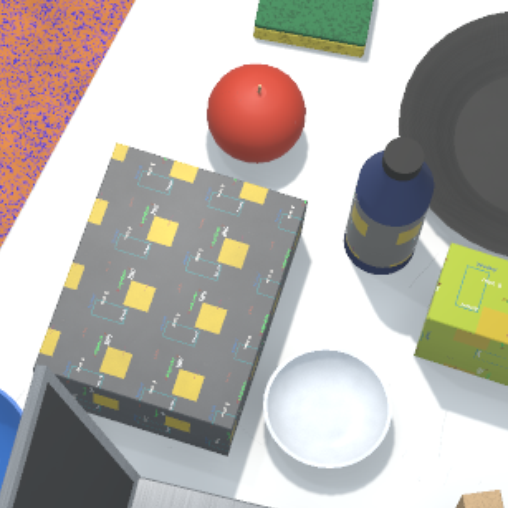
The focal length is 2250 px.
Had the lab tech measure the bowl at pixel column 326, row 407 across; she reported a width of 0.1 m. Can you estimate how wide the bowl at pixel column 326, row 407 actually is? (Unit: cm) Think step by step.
True size = 10.0 cm, as given
So the width is 10.0 cm.
